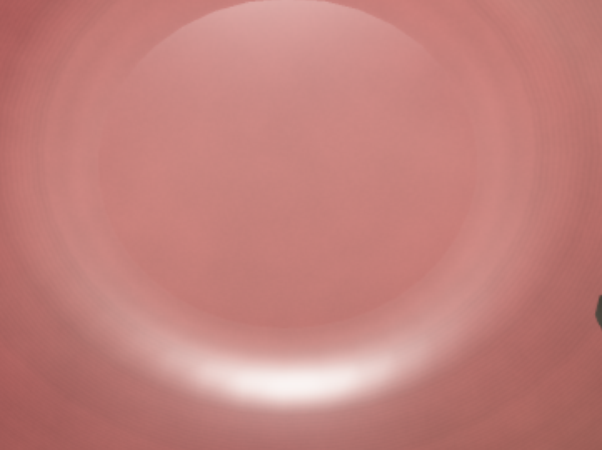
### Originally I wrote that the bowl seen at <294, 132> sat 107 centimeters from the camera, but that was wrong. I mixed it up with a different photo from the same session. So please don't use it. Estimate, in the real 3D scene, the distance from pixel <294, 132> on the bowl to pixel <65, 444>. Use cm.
9 centimeters

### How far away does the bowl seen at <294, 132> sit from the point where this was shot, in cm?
15 centimeters

